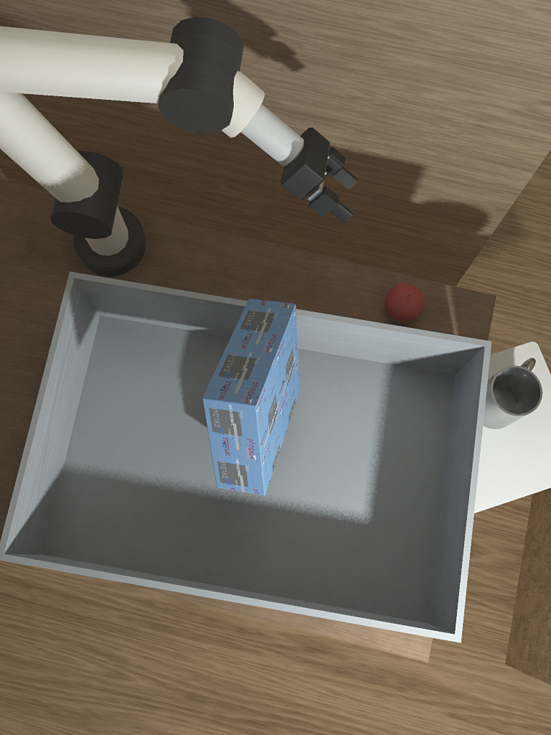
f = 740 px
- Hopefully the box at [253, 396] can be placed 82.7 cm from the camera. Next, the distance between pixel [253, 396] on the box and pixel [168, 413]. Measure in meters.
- 0.361 m.
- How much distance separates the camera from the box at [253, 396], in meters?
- 0.839 m.
